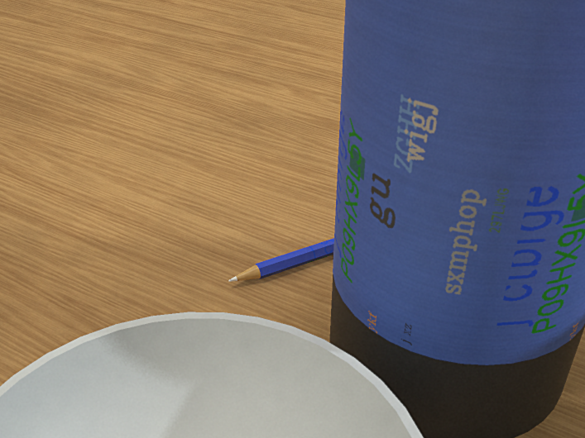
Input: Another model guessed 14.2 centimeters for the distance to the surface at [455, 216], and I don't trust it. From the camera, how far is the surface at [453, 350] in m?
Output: Somewhere near 0.22 m.
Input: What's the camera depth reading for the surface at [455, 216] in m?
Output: That's 0.193 m.
